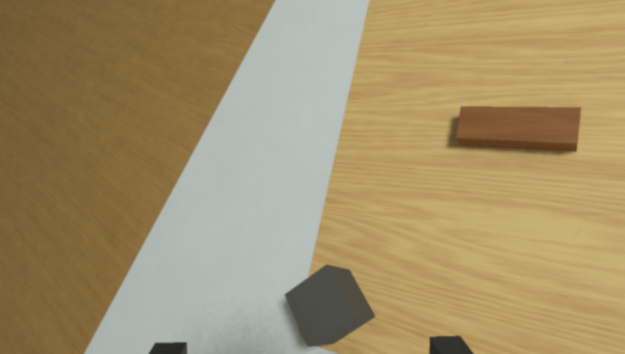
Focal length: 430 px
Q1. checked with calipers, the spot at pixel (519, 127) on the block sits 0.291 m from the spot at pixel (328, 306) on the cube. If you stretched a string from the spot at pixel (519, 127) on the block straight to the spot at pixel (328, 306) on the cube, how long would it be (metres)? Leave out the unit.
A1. 0.291

